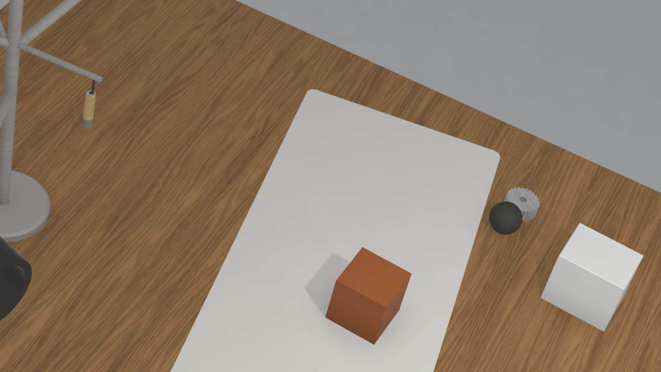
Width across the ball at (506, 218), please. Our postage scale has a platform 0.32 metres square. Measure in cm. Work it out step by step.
Depth ≈ 181.7 cm
Opposite edges: (489, 218), (522, 218)
Span in the image = 522 − 489 = 33 px
Focal length ≈ 1520 px
Real span = depth × span in the image ÷ focal length = 181.7 × 33 ÷ 1520 = 3.9 cm
